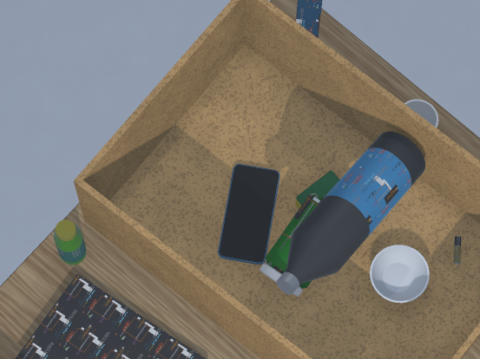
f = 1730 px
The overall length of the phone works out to 16 centimeters.
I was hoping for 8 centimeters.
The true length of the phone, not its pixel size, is 16 centimeters.
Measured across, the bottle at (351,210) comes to 8 centimeters.
